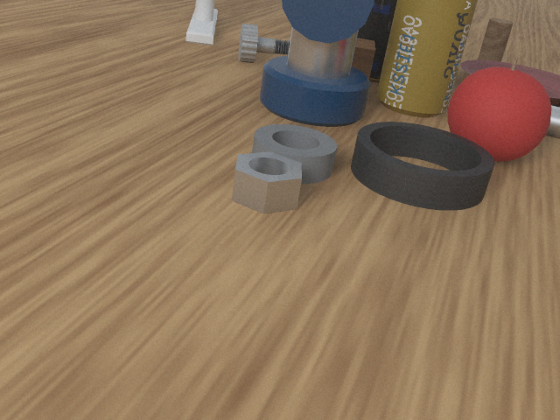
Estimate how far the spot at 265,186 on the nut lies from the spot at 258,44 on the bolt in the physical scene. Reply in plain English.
Roughly 32.6 cm in a straight line.
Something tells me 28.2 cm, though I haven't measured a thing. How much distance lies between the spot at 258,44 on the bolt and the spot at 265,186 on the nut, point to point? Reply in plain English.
32.6 cm or so.
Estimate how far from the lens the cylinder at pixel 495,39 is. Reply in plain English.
77.6 cm or so.
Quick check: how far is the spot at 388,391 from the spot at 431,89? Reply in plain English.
Close to 35.9 cm.
